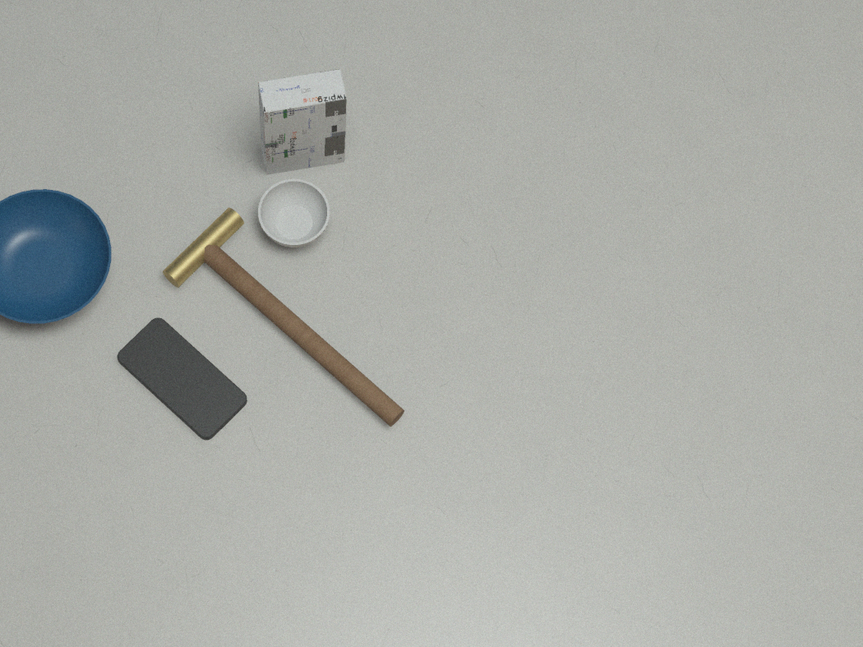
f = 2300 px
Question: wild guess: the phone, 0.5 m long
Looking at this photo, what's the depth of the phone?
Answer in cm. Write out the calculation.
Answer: Real span ≈ 15.0 cm
Edges: (136, 335), (229, 421)
Span in the image = √((229 - 136)² + (421 - 335)²) = 127 px
Distance = focal length × real span / span in the image = 2300 × 15.0 / 127 = 271.7 cm
